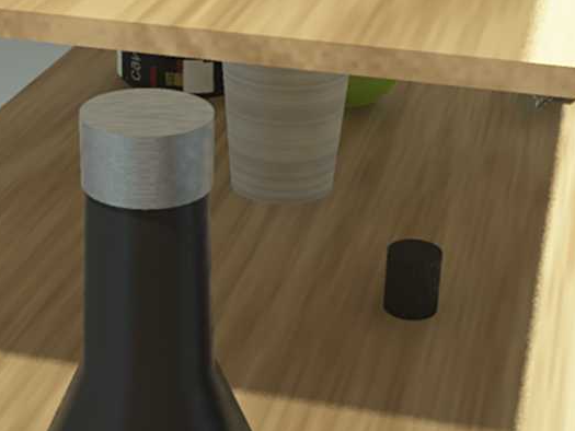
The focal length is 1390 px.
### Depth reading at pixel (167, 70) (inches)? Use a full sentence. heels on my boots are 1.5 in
Seen from the camera, pixel (167, 70) lies at a depth of 28.2 in.

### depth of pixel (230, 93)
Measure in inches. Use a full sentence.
Seen from the camera, pixel (230, 93) lies at a depth of 23.6 in.

